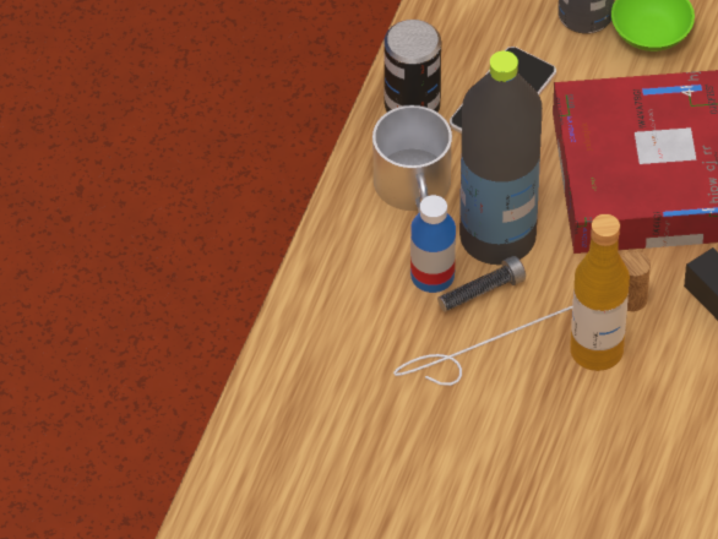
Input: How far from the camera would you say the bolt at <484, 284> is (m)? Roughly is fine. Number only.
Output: 4.3
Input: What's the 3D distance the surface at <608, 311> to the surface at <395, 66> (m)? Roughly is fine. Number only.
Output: 0.4
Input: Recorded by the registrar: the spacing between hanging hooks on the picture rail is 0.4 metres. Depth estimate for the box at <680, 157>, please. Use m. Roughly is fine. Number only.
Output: 4.4
